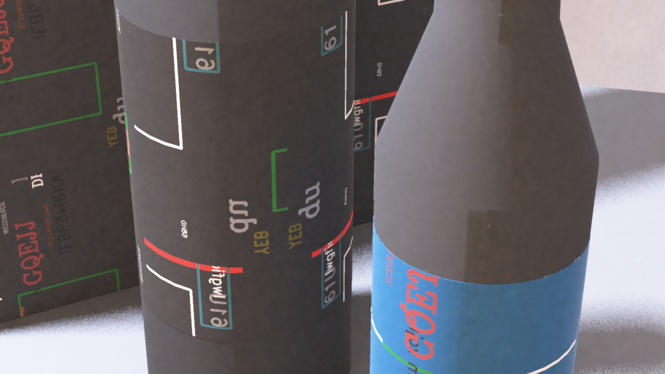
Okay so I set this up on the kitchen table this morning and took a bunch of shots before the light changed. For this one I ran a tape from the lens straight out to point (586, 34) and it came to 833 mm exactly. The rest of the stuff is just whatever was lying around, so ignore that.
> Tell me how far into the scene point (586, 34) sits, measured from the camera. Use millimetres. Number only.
833
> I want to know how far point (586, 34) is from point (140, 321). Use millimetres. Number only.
446
